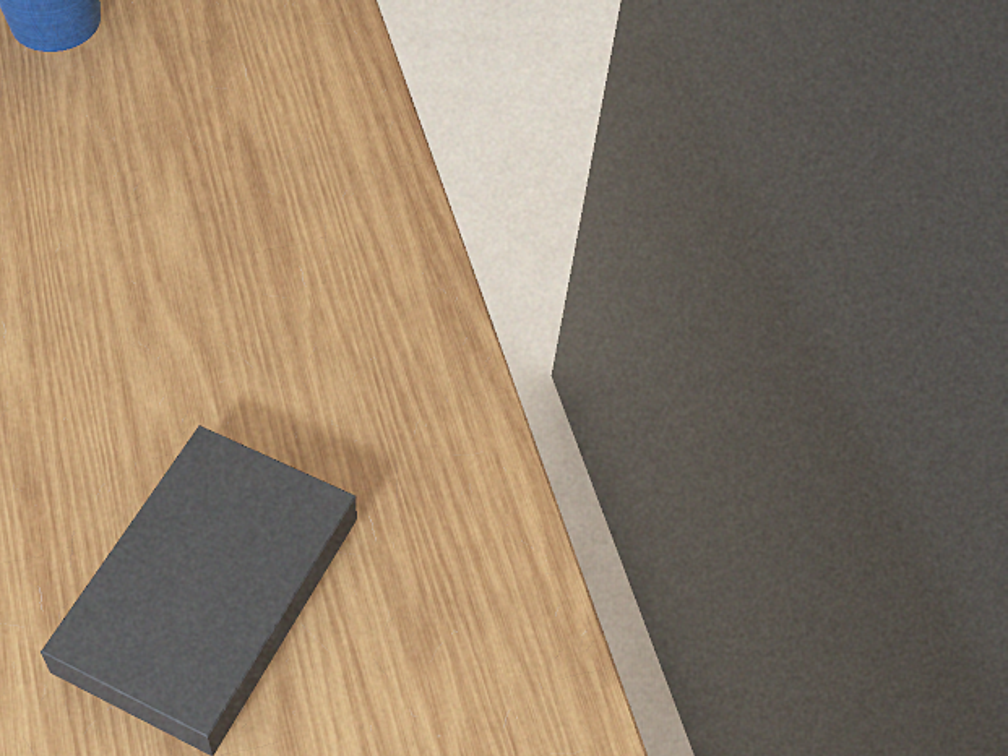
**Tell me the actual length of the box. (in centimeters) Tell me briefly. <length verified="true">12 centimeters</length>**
It's 12 centimeters long.

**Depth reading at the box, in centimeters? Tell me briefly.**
Depth: 56.1 centimeters.

